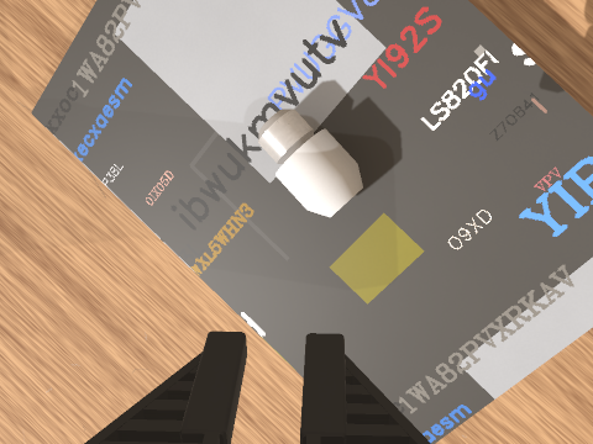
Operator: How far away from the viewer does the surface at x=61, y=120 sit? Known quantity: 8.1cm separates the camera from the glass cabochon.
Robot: Depth: 22.4cm.
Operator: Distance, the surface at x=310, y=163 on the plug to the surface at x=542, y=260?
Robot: 8.2cm
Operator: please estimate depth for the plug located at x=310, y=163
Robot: That's 17.1cm.
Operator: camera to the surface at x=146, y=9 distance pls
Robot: The camera is 20cm from the surface at x=146, y=9.
